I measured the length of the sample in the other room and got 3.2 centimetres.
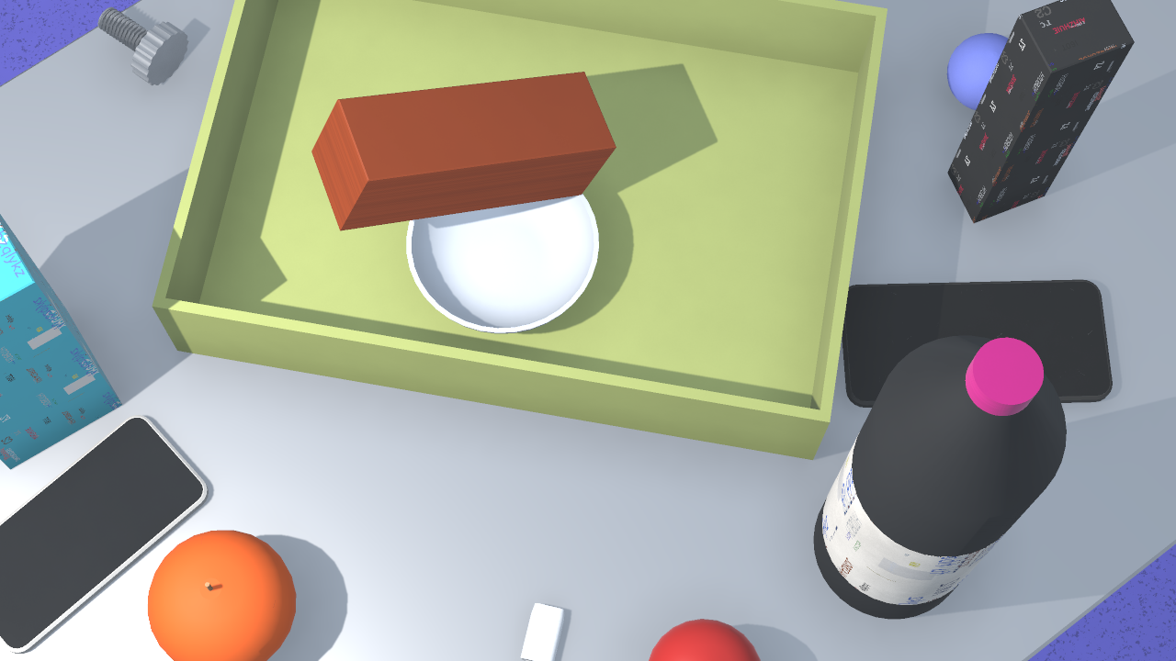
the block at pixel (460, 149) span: 16.6 centimetres
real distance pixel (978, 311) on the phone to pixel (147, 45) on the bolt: 52.6 centimetres
